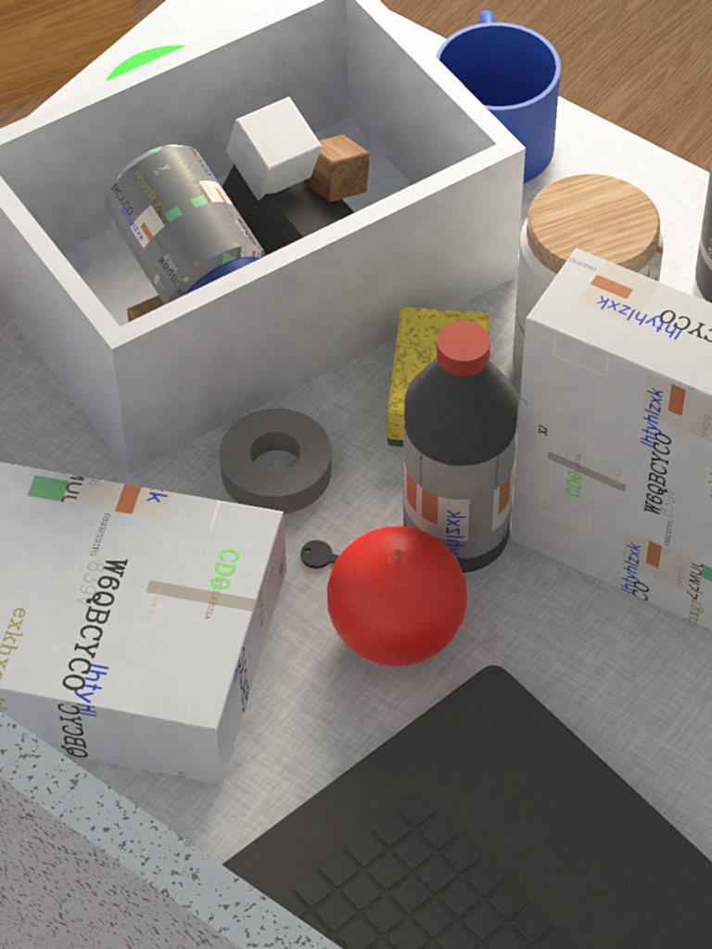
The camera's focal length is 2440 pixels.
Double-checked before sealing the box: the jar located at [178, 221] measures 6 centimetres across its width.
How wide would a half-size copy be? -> 3 centimetres
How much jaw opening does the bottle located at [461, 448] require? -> 6 centimetres
